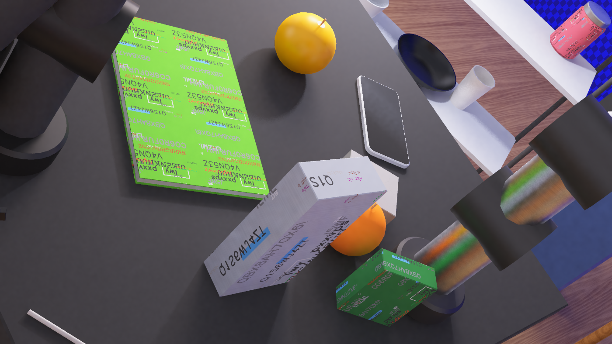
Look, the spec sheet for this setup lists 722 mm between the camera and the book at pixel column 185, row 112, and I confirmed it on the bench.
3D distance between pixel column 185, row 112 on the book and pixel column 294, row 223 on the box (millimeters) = 188
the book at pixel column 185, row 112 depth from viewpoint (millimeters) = 722
